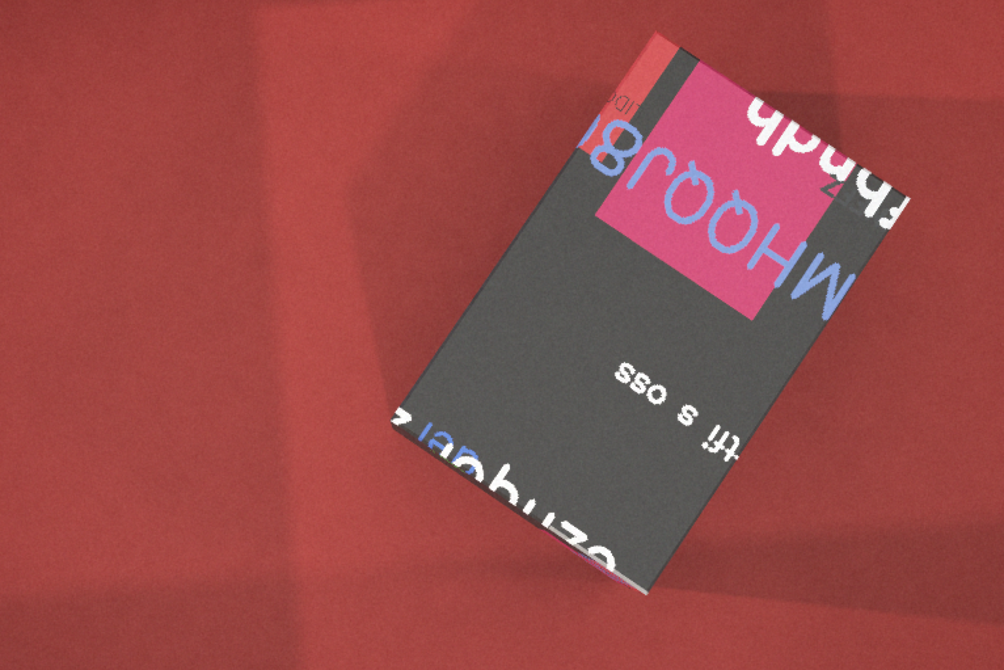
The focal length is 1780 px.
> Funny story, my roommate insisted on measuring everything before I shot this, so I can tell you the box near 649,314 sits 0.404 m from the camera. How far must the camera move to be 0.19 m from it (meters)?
0.214
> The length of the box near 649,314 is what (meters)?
0.11
